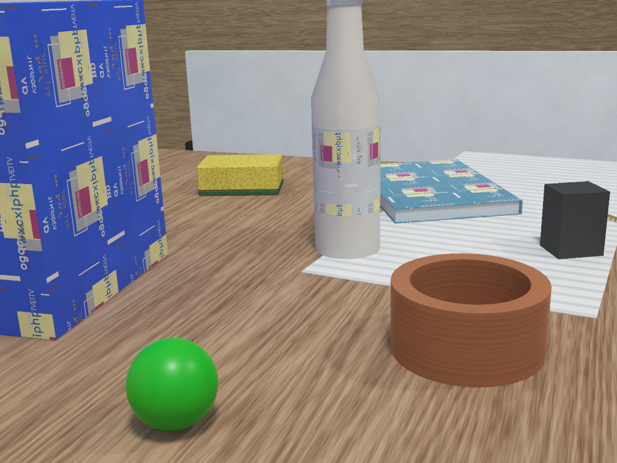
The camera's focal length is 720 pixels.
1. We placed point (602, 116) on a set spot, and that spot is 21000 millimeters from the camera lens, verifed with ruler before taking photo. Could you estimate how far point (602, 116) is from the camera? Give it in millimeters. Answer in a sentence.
21000 millimeters can't be right. It looks like about 1108 millimeters.
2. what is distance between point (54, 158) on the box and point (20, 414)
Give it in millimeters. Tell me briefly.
Around 170 millimeters, point to point.
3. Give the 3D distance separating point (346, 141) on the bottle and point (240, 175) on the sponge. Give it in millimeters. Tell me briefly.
Roughly 265 millimeters in a straight line.
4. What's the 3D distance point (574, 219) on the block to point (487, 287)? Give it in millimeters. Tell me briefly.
Just about 163 millimeters.
